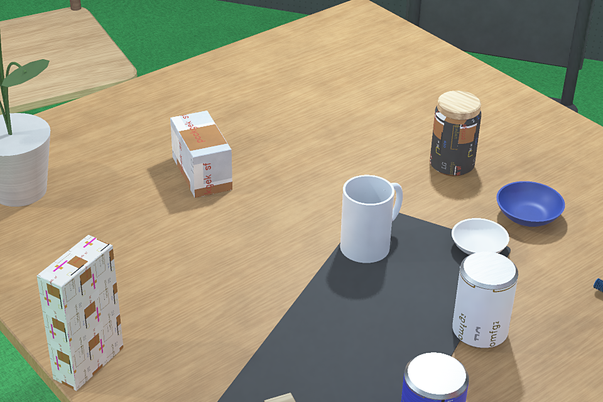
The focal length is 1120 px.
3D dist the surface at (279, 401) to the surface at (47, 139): 58 cm
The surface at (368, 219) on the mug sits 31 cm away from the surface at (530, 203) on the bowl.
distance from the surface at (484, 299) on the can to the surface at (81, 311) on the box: 50 cm
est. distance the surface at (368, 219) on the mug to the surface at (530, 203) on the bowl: 31 cm
